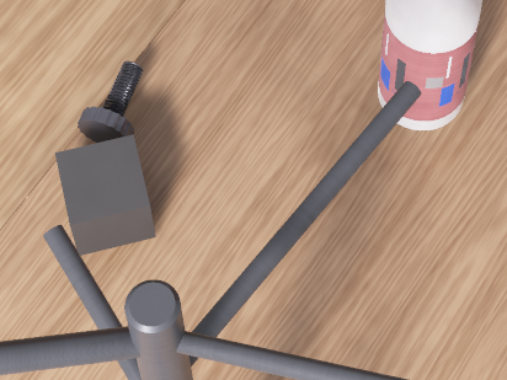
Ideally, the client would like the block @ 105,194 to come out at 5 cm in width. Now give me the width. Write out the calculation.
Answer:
Distance from the camera ≈ 109.5 cm
Opposite edges: (66, 204), (144, 186)
Apparent span = sqrt((144 - 66)^2 + (204 - 186)^2) = 80 px
Focal length ≈ 1670 px
Real span = distance from the camera * apparent span / focal length = 109.5 * 80 / 1670 = 5.2 cm
